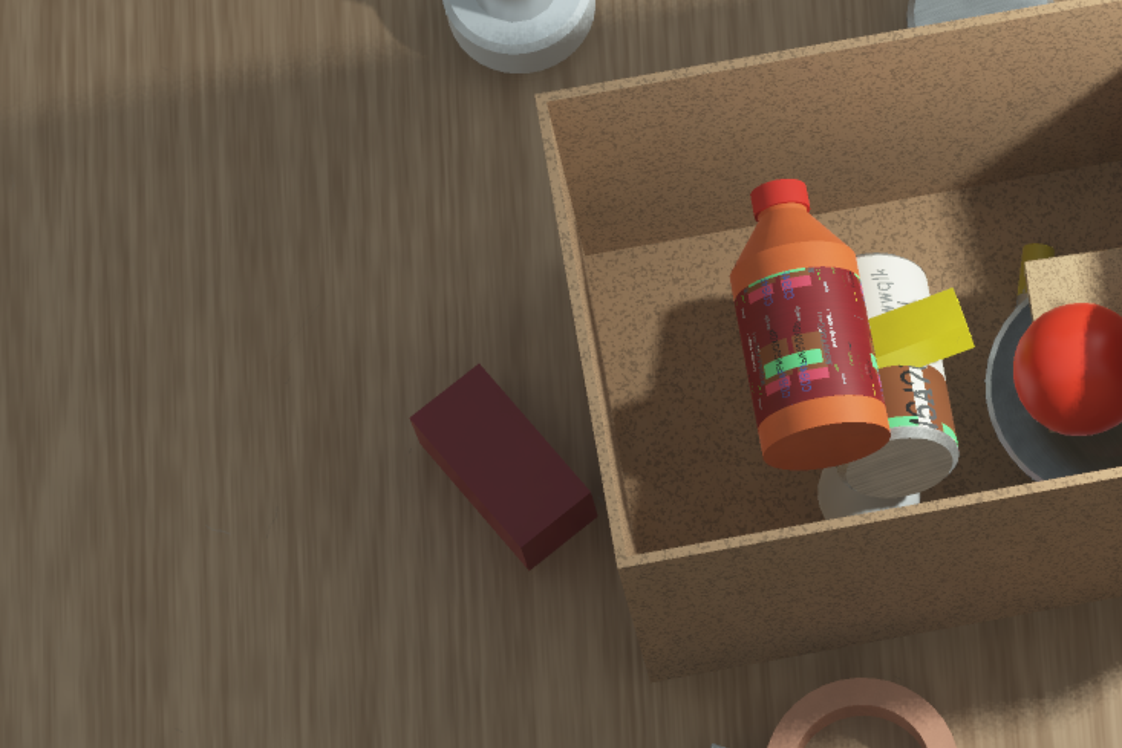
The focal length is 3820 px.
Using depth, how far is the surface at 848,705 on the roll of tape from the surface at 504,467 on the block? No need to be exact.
0.2 metres
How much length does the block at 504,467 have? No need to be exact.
0.1 metres
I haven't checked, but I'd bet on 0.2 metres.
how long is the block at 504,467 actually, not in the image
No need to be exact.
0.1 metres
